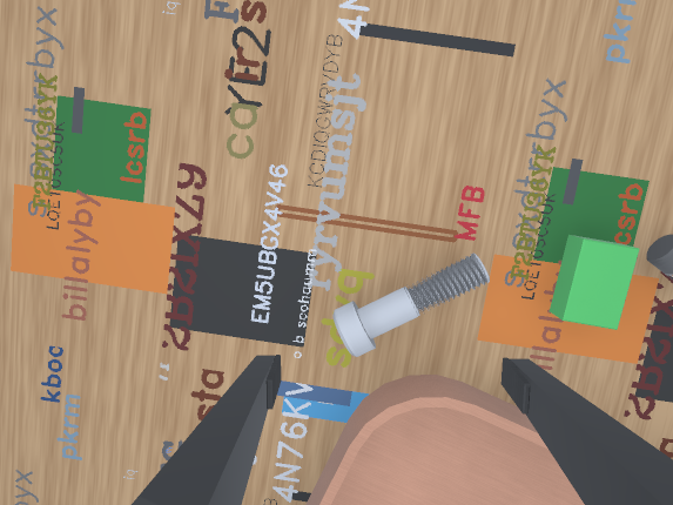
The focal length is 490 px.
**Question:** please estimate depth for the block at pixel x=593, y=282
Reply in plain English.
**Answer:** 226 mm from the camera.

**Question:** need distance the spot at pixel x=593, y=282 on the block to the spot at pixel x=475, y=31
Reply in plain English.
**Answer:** About 127 mm apart.

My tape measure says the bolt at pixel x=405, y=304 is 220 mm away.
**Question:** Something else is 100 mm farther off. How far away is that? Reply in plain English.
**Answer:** That comes to 320 mm.

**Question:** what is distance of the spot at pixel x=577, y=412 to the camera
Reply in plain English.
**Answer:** The depth is 122 mm.

